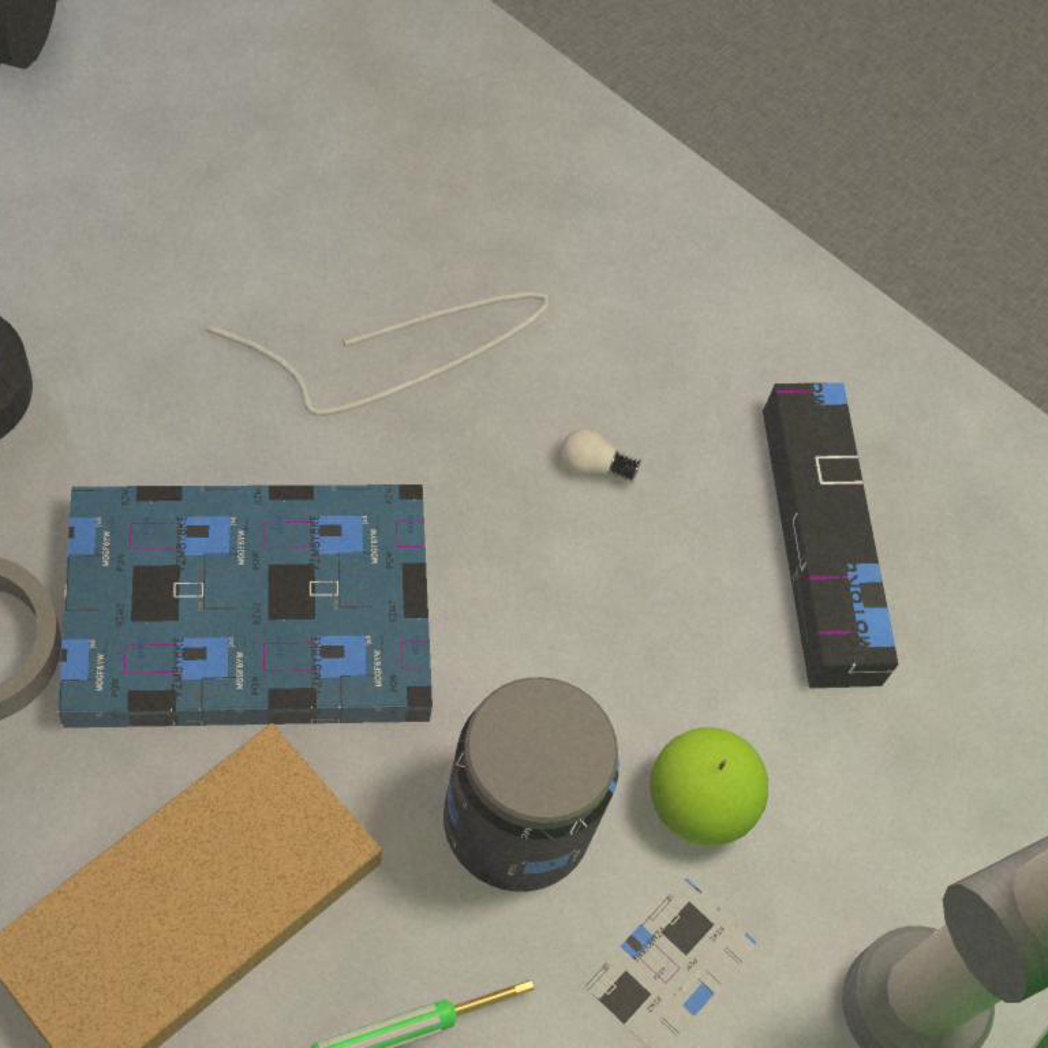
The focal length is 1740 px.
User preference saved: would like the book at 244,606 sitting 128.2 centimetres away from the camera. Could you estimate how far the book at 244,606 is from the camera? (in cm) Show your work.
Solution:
Real size ≈ 21.0 cm
Endpoints: (64, 607), (427, 605)
Size in the image = sqrt((427 - 64)^2 + (607 - 605)^2) = 363 px
Depth = focal length * real size / size in the image = 1740 * 21.0 / 363 = 100.7 cm
